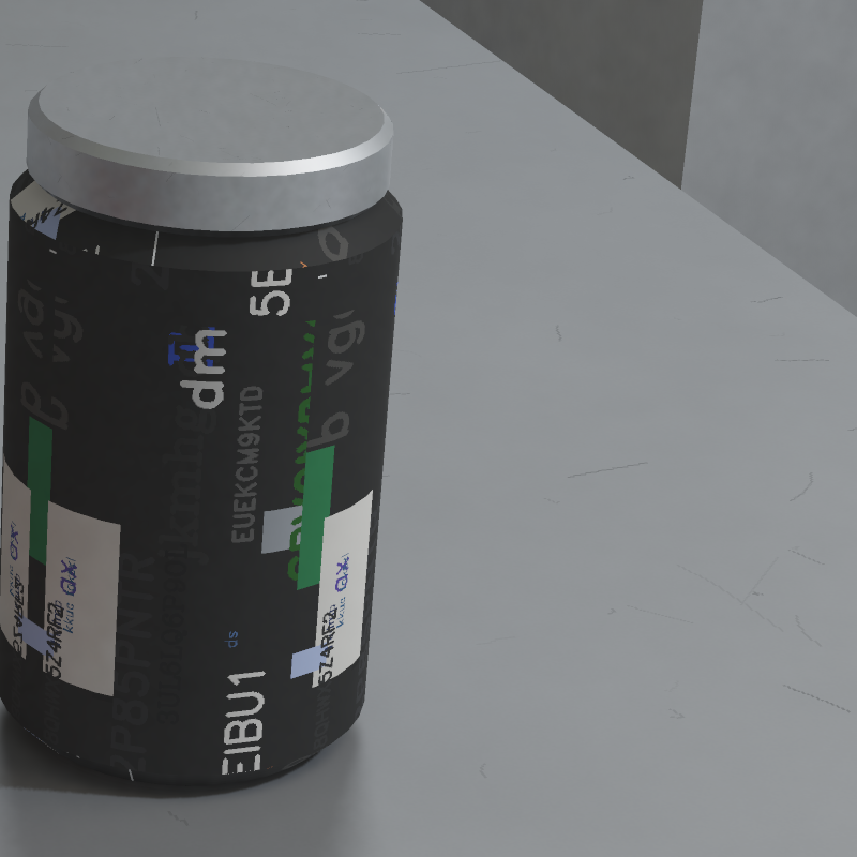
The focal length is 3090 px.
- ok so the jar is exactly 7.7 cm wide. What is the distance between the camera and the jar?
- approximately 59.8 cm
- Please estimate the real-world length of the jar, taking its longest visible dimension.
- approximately 15 cm
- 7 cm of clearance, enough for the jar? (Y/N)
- N
